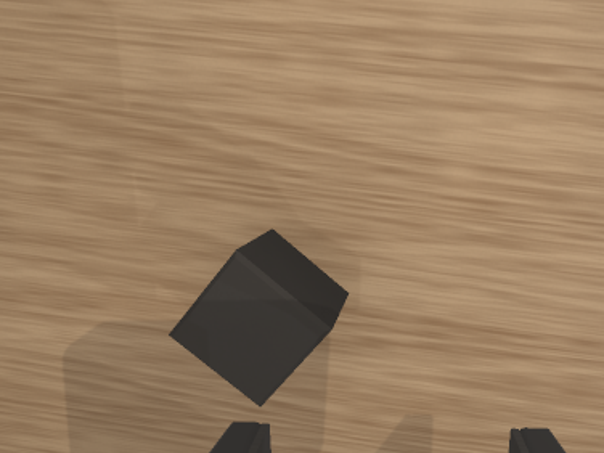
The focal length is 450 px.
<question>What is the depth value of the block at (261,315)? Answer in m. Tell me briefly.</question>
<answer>Around 0.11 m.</answer>
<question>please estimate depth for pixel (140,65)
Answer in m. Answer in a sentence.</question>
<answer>It's roughly 0.137 m from the lens.</answer>
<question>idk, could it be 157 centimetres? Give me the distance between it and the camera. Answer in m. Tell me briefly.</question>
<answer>Looks like 0.137 m.</answer>
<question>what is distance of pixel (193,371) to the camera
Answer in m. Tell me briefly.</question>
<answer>Roughly 0.152 m.</answer>
